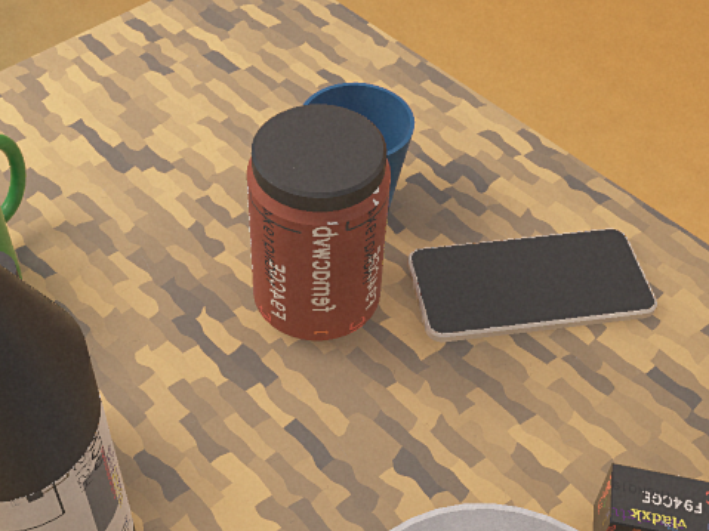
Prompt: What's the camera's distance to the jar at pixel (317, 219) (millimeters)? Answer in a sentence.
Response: It's roughly 553 mm from the lens.

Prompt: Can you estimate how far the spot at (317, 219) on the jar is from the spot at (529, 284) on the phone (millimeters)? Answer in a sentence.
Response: I get 179 mm.

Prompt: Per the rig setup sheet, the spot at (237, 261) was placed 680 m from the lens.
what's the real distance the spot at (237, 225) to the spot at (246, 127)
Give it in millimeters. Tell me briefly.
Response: Approximately 99 mm.

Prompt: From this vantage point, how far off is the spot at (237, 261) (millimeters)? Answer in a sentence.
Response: Roughly 681 mm. The 680 m figure must have the wrong number or unit.

